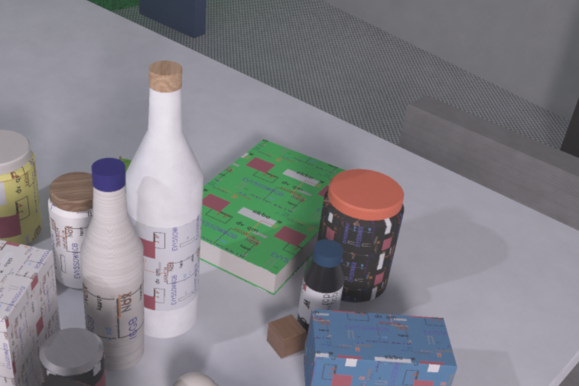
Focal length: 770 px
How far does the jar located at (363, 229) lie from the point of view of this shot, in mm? Roughly 818 mm from the viewpoint.
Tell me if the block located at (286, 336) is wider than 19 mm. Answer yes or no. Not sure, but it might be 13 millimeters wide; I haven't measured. yes
